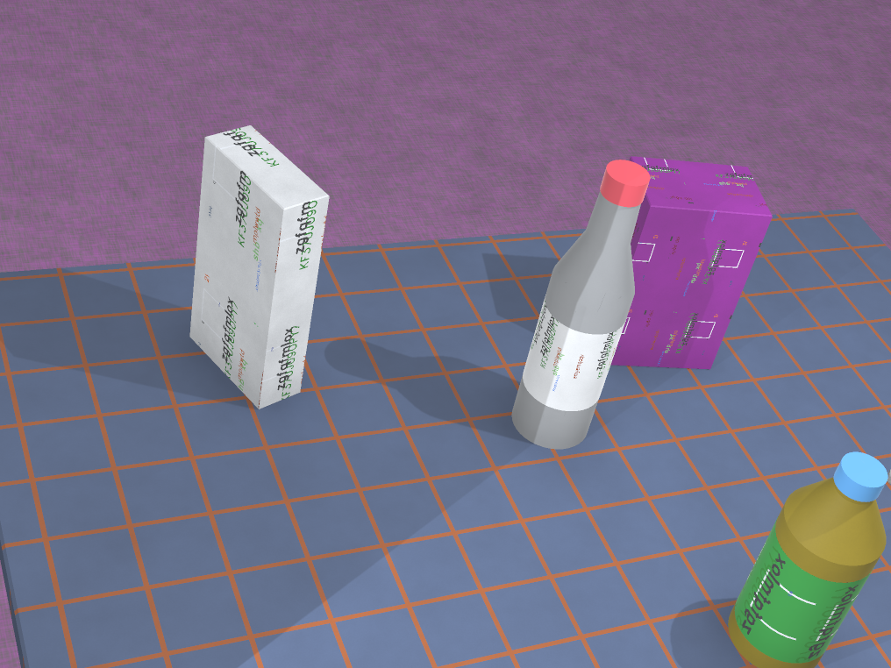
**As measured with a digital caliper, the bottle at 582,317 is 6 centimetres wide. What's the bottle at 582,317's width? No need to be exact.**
The bottle at 582,317 has a width of 6 centimetres.

